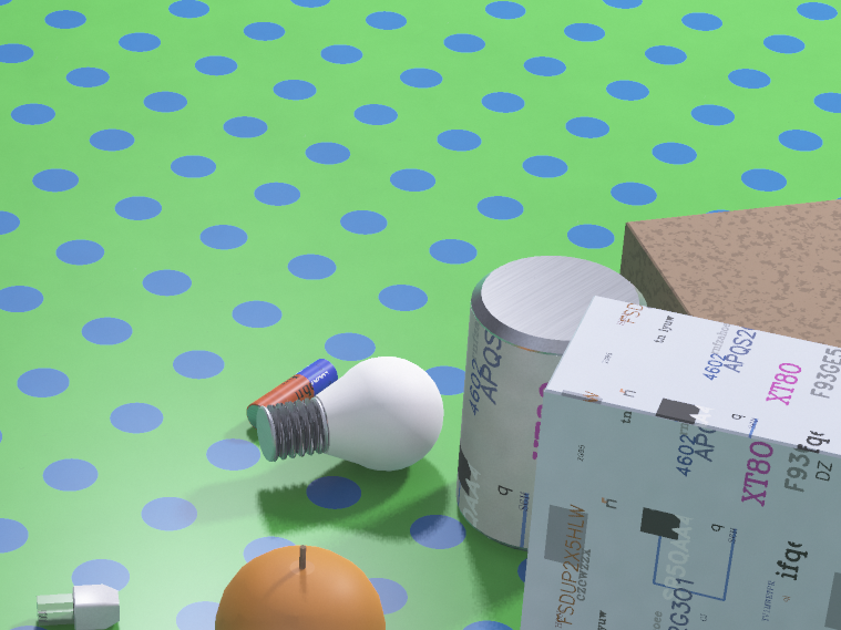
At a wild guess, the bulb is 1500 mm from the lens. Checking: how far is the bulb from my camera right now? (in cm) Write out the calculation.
Physical span ≈ 4.0 cm
Edge pixels: (349, 370), (349, 461)
Span in pixels = 461 - 370 = 91 px
Focal length ≈ 2550 px
Depth = focal length · physical span / span in pixels = 2550 · 4.0 / 91 = 112.1 cm
